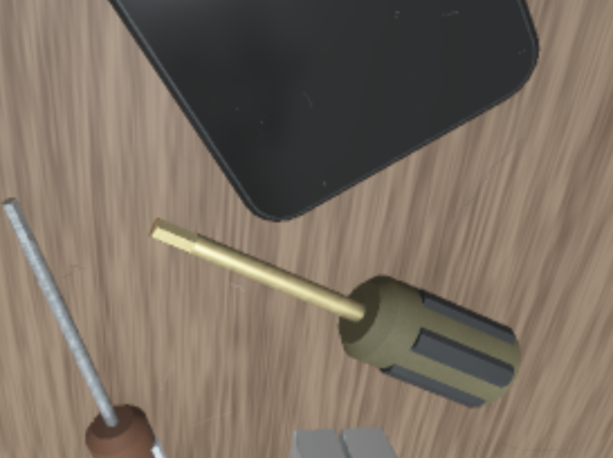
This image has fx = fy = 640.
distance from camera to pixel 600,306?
19.5 cm

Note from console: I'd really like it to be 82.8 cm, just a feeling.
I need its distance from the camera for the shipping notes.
19.5 cm

